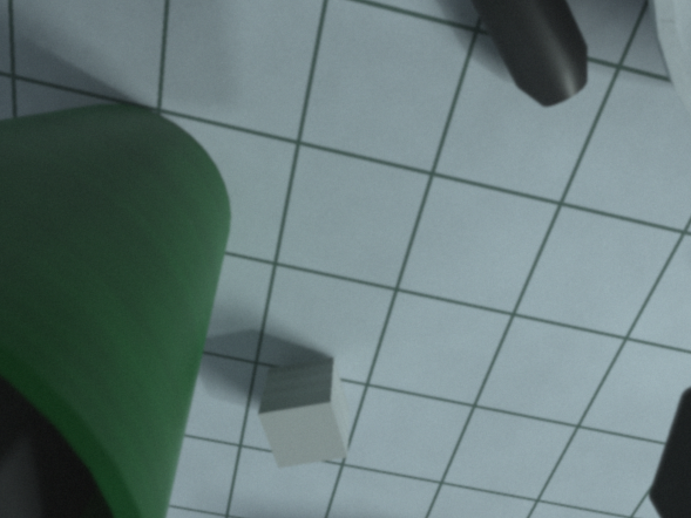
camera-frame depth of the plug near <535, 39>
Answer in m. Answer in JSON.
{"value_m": 0.116}
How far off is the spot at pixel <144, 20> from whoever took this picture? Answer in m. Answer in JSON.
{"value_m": 0.132}
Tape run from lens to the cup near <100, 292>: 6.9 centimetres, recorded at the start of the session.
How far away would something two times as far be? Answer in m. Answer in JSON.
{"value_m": 0.138}
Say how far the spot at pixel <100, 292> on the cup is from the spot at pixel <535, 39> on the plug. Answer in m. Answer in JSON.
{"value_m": 0.098}
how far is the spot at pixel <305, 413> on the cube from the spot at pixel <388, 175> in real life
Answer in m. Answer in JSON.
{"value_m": 0.07}
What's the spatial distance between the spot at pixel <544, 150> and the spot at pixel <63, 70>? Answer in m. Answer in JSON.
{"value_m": 0.122}
